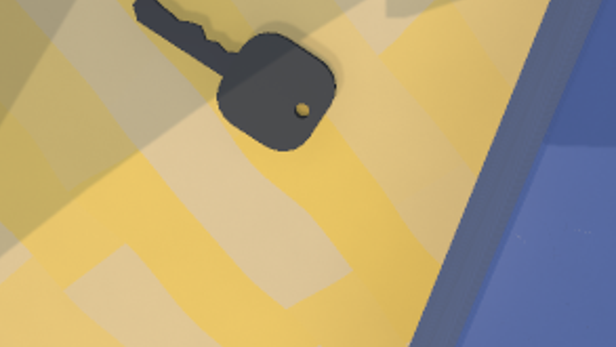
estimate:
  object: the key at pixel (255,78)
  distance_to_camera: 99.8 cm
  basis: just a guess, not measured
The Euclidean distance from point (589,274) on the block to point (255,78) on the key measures 10.6 cm.
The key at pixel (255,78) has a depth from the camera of 25.6 cm.
